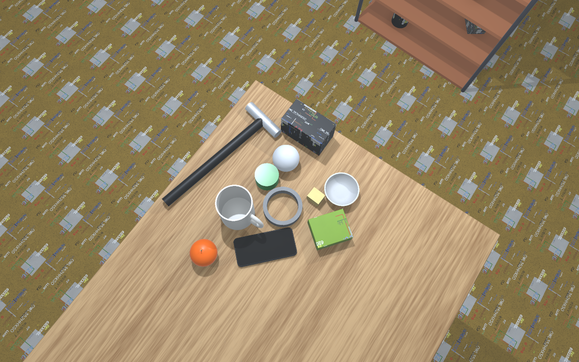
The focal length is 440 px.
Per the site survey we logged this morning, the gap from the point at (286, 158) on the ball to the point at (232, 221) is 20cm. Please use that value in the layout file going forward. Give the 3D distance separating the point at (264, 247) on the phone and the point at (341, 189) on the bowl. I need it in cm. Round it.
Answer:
~24cm
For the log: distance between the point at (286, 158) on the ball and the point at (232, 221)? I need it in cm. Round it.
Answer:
20cm
